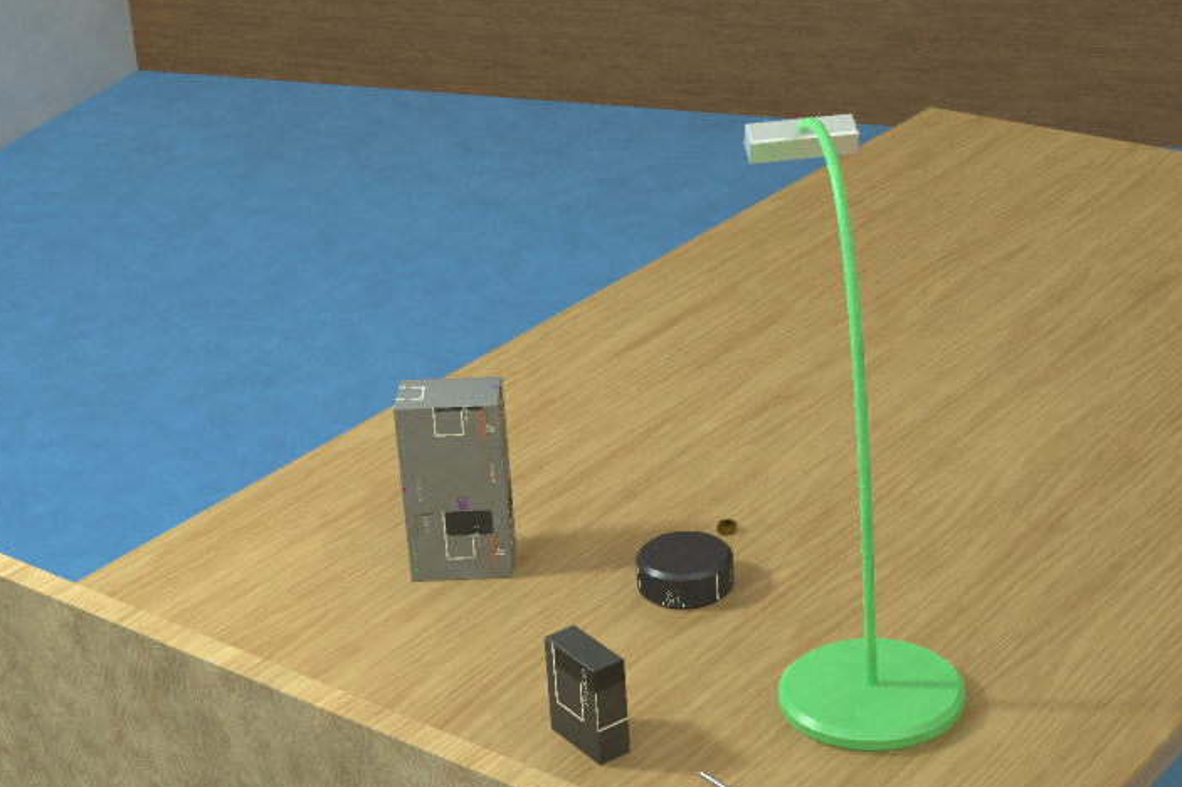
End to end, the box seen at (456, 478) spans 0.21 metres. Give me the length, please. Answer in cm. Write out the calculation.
True size ≈ 21.0 cm, as given
There's nothing to calculate: the length is 21.0 cm.
